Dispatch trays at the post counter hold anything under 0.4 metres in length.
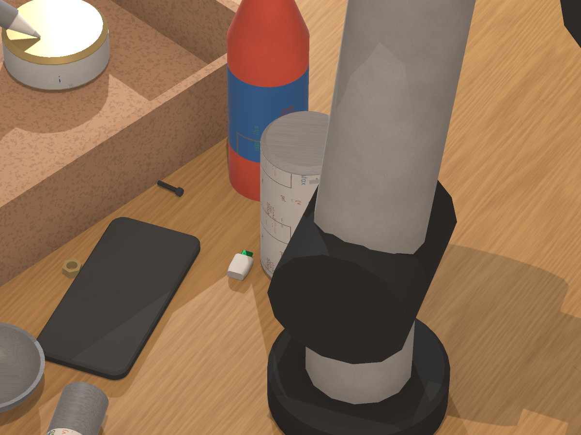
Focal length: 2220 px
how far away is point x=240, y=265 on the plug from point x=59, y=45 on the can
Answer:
Around 0.26 metres.
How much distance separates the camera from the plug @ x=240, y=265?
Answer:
Around 1.62 metres.
